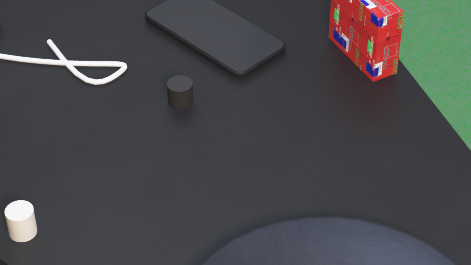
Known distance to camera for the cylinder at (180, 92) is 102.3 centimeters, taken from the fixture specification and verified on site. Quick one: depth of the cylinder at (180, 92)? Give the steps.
Depth: about 102.3 cm (as stated)
Answer: 102.3 cm
